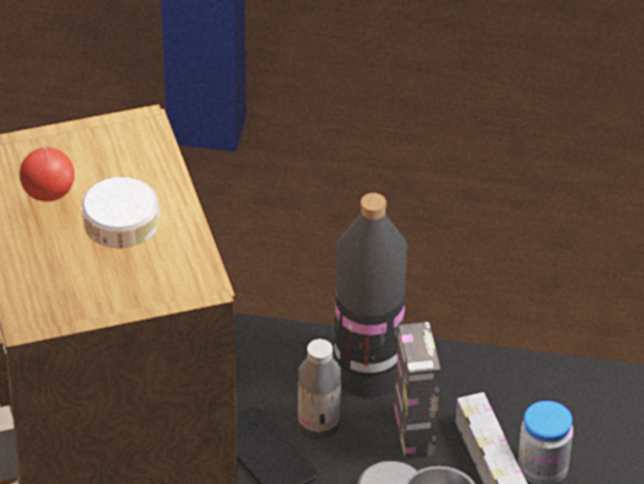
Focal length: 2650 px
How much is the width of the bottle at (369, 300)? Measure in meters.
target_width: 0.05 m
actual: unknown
0.09 m.

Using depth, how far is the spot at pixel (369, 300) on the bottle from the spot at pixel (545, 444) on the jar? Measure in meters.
0.28 m.

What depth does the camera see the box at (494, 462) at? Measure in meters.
3.32 m.

